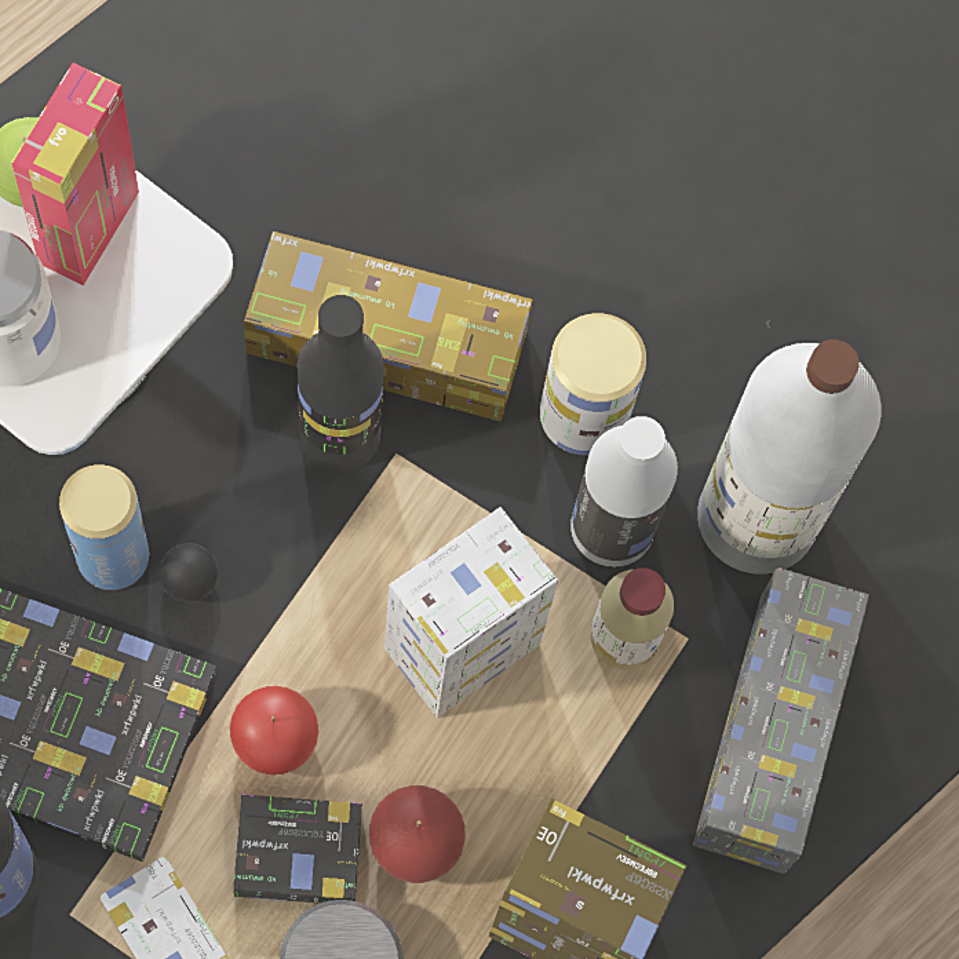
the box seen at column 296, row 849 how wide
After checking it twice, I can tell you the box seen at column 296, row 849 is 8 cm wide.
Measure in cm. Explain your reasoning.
Physical span = 8.0 cm (given)
So the width is 8.0 cm.
